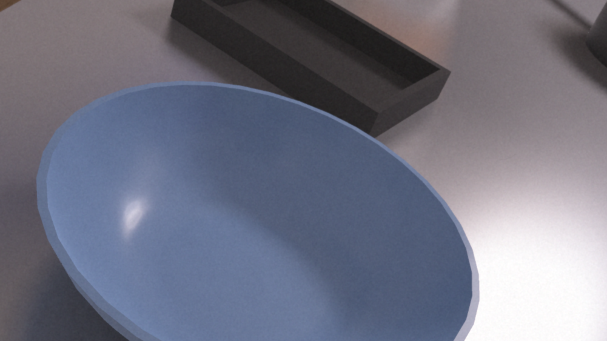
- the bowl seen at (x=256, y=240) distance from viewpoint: 29 centimetres
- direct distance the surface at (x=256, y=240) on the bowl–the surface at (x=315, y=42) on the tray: 21.6 centimetres
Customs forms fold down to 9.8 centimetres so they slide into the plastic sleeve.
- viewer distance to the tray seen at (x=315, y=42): 47.1 centimetres
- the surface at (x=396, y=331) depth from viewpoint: 25.7 centimetres
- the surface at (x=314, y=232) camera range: 30.5 centimetres
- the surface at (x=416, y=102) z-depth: 43.1 centimetres
